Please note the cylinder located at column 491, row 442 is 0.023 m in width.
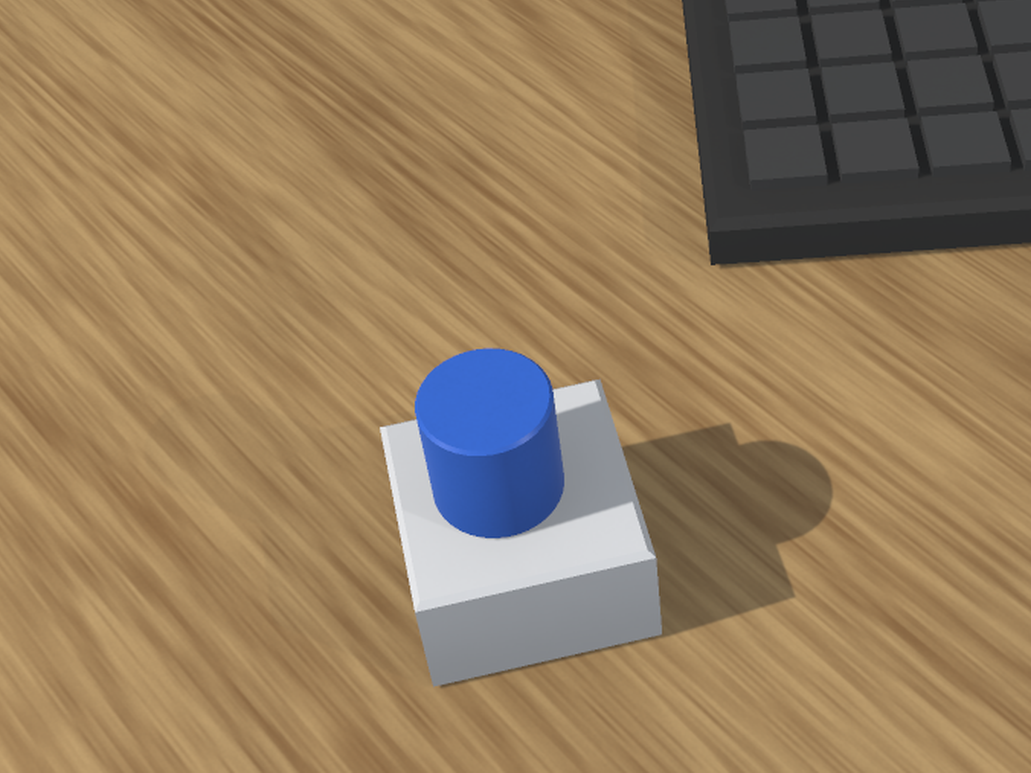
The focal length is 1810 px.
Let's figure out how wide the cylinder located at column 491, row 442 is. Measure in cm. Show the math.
Actual span = 2.3 cm, as given
Answer: 2.3 cm
